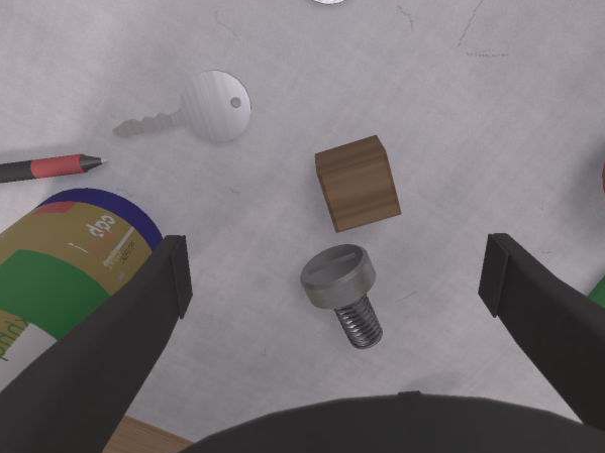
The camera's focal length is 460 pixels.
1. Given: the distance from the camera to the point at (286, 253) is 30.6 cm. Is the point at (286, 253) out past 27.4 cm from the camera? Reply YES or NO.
YES
